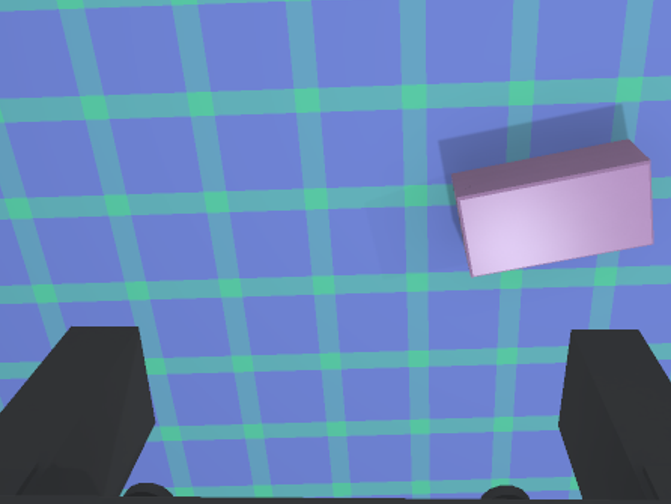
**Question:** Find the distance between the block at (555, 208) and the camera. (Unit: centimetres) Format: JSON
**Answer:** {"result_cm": 26.3}

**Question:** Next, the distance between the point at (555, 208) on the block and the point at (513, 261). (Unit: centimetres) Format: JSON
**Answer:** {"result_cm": 2.8}

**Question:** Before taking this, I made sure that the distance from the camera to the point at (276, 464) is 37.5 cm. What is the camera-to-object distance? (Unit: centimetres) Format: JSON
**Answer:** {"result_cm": 37.5}

